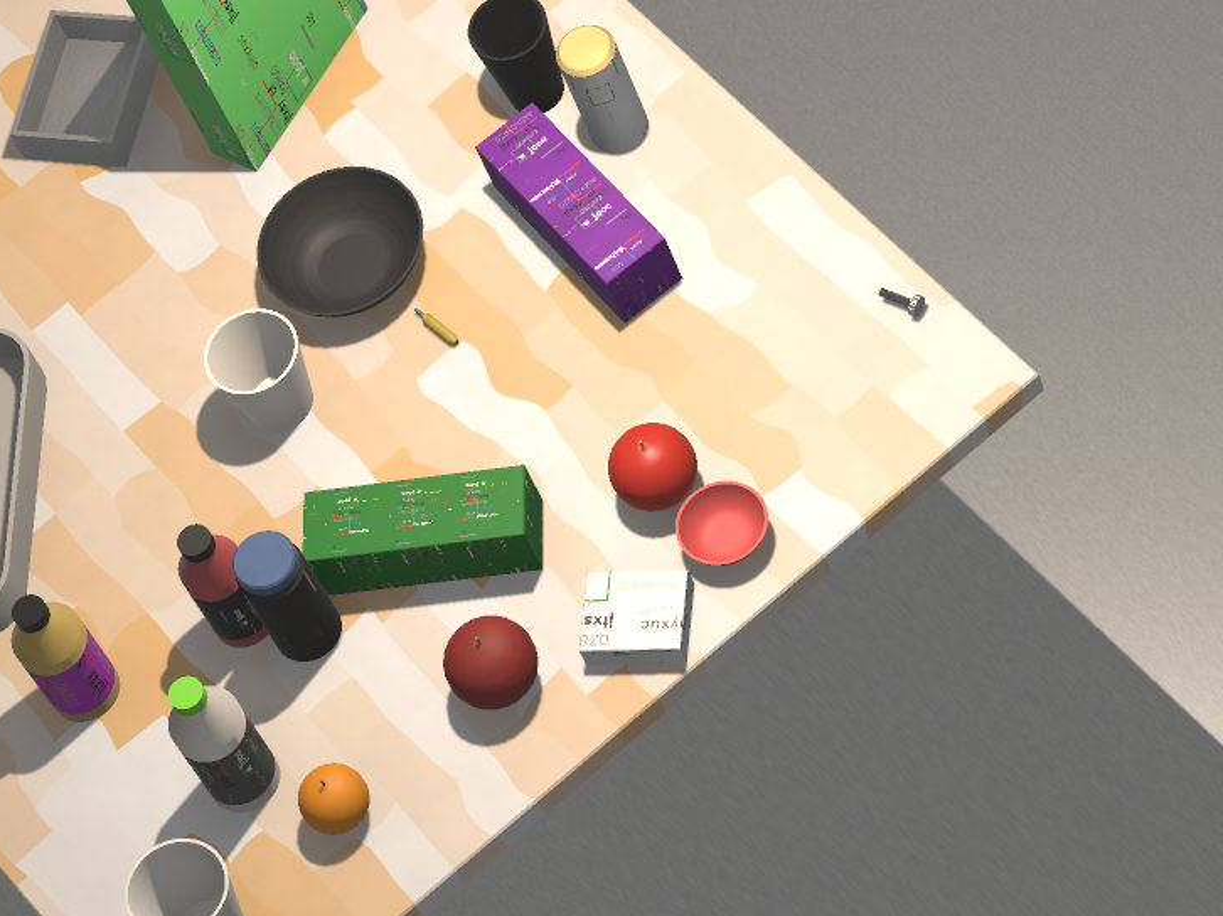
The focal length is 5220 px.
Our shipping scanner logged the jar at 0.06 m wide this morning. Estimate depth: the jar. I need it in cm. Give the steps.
Physical size = 6.0 cm (given)
Opposite edges: (256, 615), (316, 577)
Size in pixels = √((316 - 256)² + (615 - 577)²) = 71 px
Distance = focal length × physical size / size in pixels = 5220 × 6.0 / 71 = 441.1 cm
